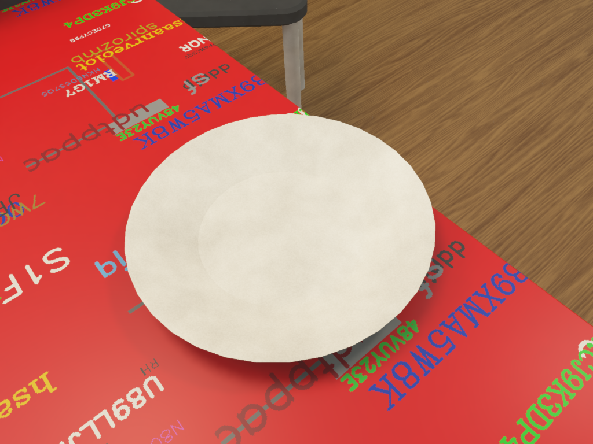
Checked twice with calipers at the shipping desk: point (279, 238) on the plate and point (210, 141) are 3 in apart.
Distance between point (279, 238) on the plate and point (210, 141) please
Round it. Based on your figure, 3 in.
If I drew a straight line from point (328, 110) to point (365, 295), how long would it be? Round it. 40 in
